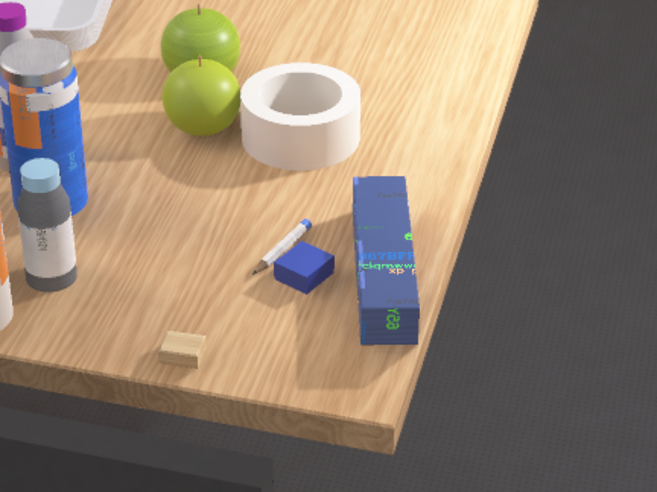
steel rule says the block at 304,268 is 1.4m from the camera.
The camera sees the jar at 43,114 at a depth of 1.406m.
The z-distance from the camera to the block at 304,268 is 1.4m.
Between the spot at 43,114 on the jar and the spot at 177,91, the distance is 0.182m.
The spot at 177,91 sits 1.555m from the camera.
